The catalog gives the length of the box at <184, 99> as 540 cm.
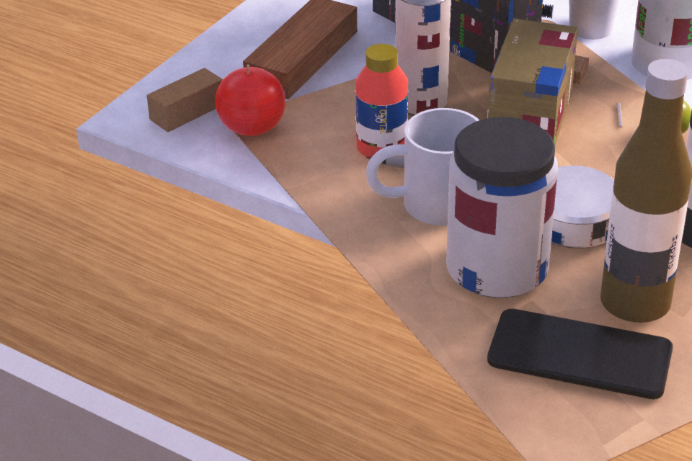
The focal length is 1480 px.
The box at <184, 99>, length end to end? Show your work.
540 cm can't be right, so I'll go by the picture.
Distance from the camera ≈ 148.4 cm
Opposite edges: (149, 117), (220, 82)
Span in pixels = √((220 - 149)² + (117 - 82)²) = 79 px
Actual span = distance from the camera × span in pixels / focal length = 148.4 × 79 / 1480 = 7.9 cm
